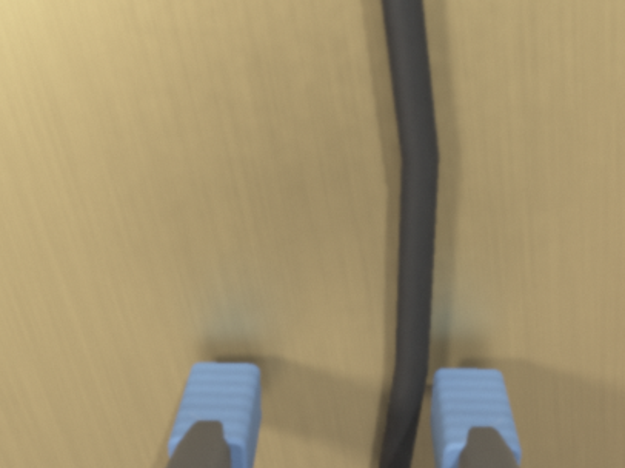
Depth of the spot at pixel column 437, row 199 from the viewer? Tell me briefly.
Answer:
Approximately 11.3 cm.
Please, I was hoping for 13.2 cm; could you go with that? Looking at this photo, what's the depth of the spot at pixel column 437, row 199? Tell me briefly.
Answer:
The depth is 11.3 cm.
